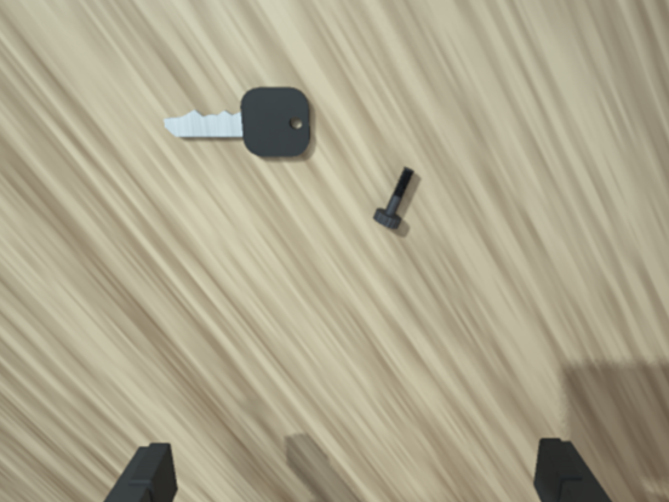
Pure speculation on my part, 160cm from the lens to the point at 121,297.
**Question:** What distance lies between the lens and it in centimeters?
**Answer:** 19.8cm.

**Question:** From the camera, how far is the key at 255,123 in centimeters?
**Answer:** 16.8cm.

